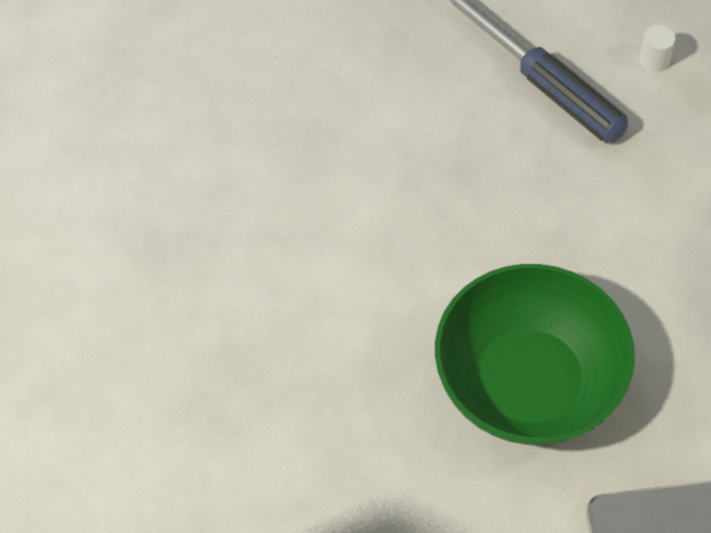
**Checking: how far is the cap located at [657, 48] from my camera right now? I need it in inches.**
38.4 inches.

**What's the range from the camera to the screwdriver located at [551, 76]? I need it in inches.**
38.3 inches.

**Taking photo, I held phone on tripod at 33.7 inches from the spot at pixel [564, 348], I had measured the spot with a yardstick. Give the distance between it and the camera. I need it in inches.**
33.7 inches.

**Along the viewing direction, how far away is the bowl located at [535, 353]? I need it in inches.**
33.7 inches.

